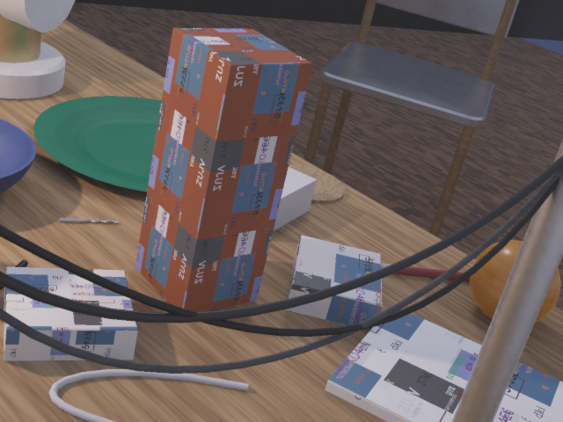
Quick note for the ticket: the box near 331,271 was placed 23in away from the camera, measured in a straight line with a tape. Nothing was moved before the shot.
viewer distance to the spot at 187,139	19.8in.
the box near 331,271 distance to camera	23in.
